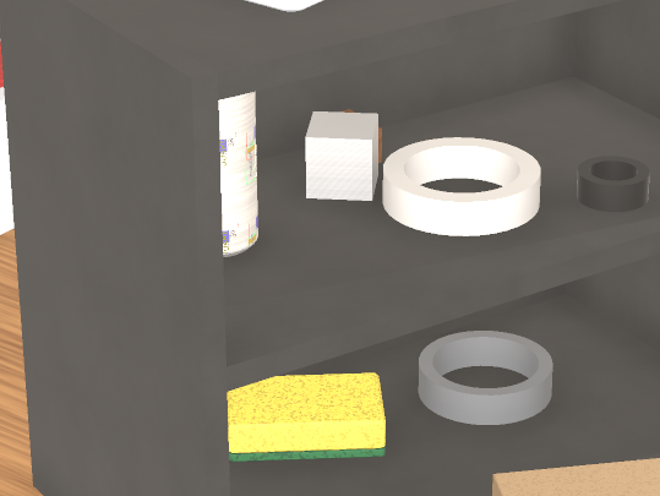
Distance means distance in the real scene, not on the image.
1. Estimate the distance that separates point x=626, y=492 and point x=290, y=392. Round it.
Just about 1 ft.
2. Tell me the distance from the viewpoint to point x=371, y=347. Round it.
About 6 ft.
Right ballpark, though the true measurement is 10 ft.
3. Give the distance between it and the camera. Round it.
According to the information above, 10 ft.
